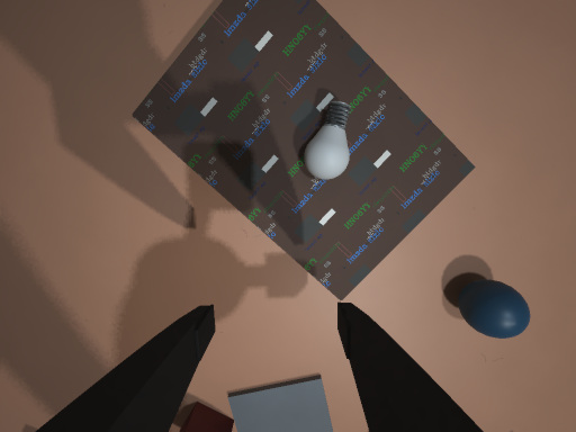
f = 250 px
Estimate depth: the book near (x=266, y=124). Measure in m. 0.159 m
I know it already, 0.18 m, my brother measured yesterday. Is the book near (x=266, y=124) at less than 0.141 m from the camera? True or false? False
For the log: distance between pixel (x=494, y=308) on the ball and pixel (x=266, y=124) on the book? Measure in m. 0.218 m
